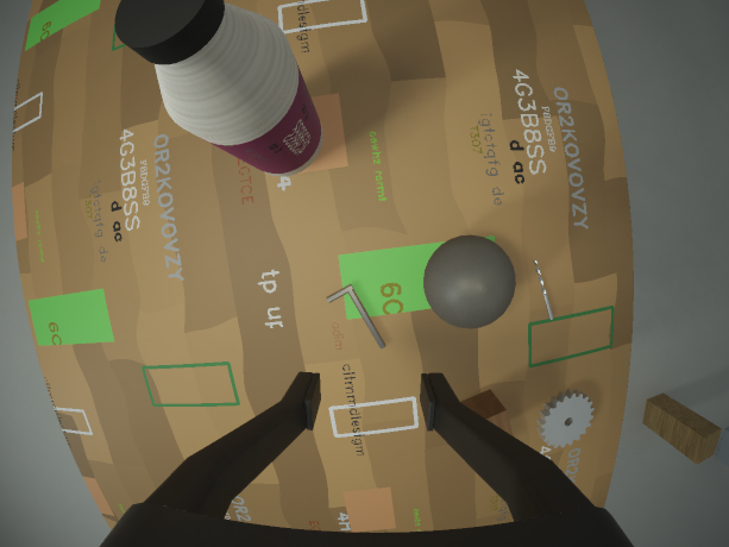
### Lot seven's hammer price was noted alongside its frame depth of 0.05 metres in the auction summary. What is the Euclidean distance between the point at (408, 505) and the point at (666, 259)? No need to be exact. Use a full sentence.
The direct distance between the point at (408, 505) and the point at (666, 259) works out to 1.45 metres.

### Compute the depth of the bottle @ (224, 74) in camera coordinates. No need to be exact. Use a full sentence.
Measured from the camera, the bottle @ (224, 74) is 0.1 metres away.

